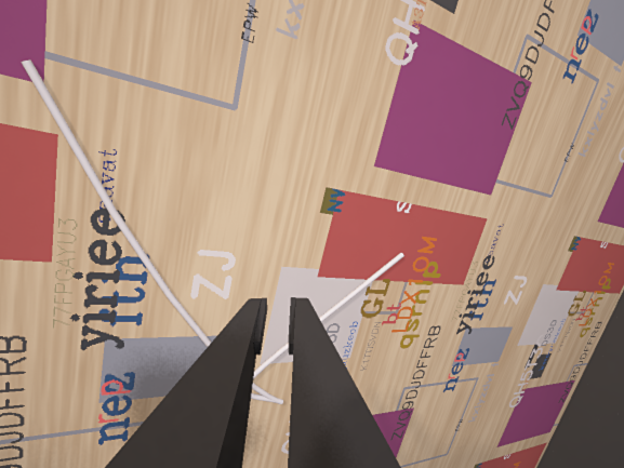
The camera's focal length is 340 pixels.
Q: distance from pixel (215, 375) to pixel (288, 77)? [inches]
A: around 7.3 in
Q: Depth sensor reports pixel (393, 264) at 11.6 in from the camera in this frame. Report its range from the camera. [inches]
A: 11.6 in
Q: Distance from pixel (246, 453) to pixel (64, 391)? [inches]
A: around 6.2 in
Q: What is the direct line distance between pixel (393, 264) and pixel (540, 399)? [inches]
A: around 16 in
